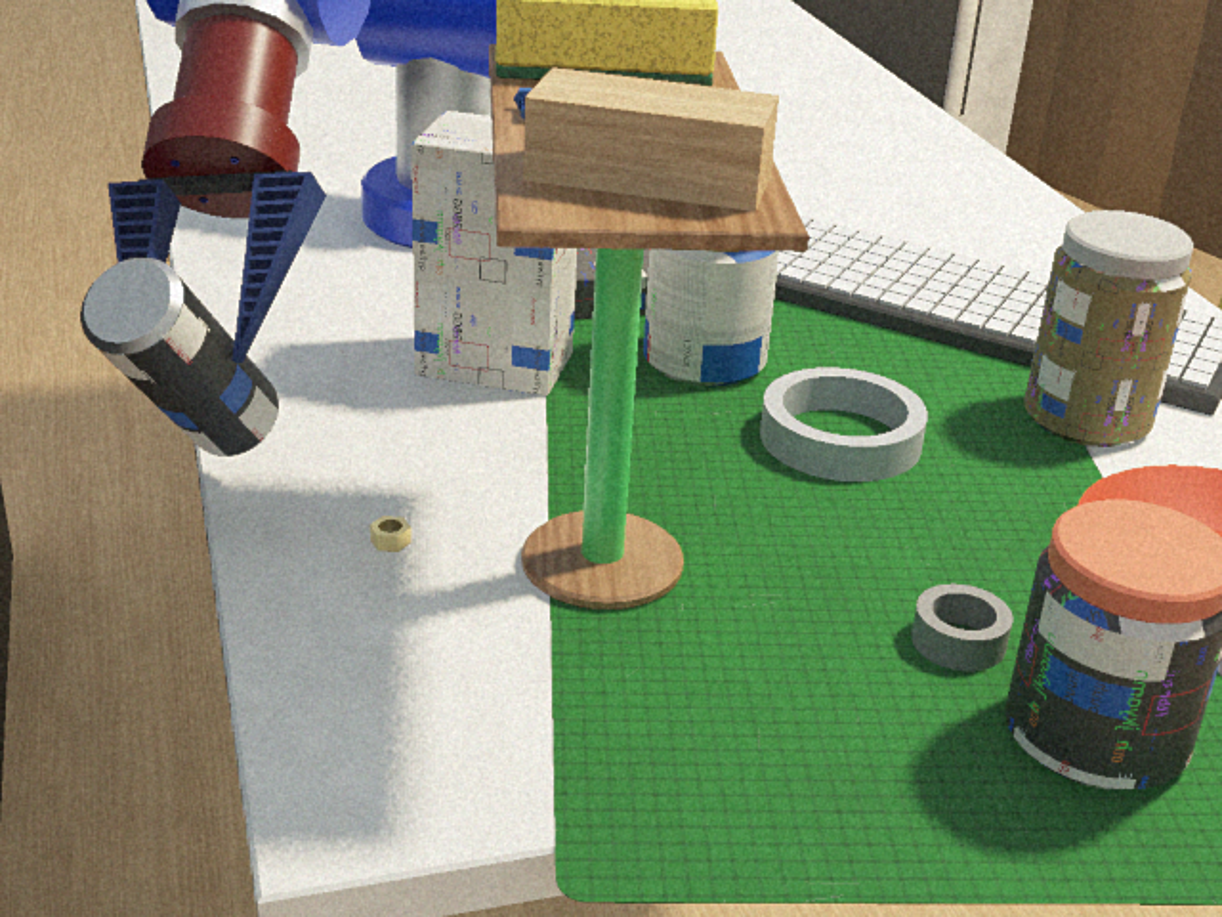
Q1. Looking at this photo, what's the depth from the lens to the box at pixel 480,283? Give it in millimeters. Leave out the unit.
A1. 984

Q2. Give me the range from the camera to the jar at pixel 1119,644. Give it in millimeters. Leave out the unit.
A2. 676

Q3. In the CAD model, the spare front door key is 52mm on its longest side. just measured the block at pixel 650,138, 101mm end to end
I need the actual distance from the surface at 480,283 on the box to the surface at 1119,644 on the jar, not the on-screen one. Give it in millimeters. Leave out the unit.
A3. 466

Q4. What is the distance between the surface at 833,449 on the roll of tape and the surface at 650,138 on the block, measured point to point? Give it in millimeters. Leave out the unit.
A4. 334

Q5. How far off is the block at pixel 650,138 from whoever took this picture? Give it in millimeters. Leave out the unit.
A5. 648

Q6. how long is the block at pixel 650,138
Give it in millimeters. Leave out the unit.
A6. 101

